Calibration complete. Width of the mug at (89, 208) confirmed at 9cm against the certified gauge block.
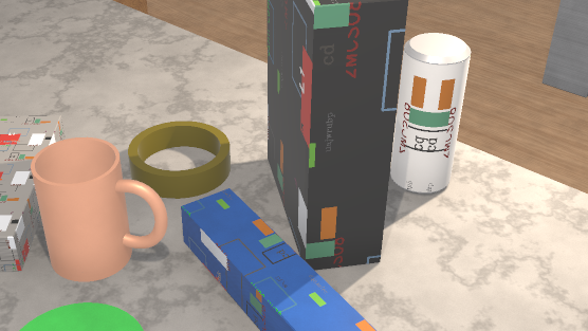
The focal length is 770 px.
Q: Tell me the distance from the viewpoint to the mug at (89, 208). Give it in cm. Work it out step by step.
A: Real size = 9.0 cm (from the question)
Opposite edges: (41, 218), (157, 193)
Size in pixels = √((157 − 41)² + (218 − 193)²) = 119 px
Distance from the camera = focal length × real size / size in pixels = 770 × 9.0 / 119 = 58.2 cm
